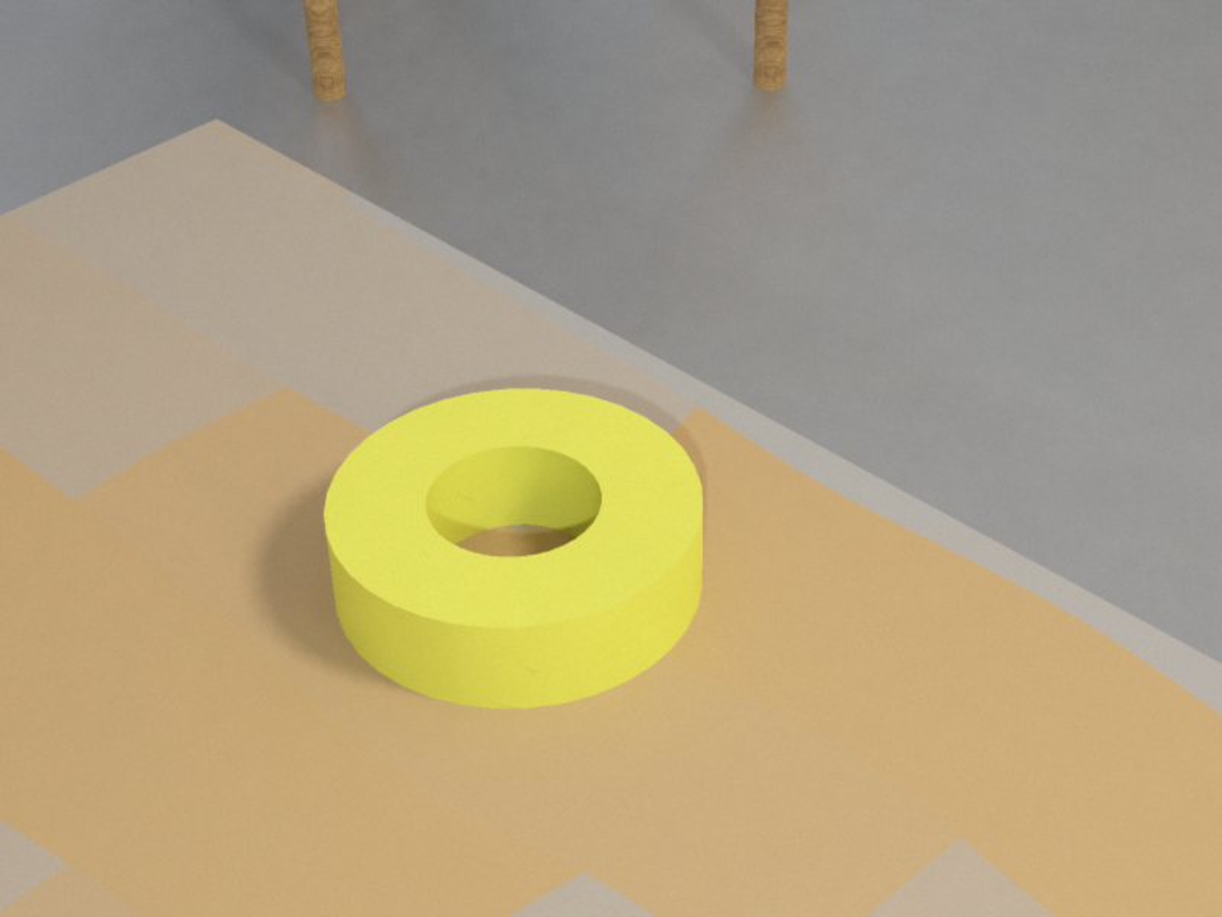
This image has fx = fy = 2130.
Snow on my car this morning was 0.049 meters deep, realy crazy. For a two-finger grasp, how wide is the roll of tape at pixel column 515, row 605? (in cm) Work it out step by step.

Depth ≈ 37.6 cm
Endpoints: (331, 557), (701, 539)
Size in pixels = √((701 - 331)² + (557 - 539)²) = 370 px
Real size = depth · size in pixels / focal length = 37.6 · 370 / 2130 = 6.5 cm
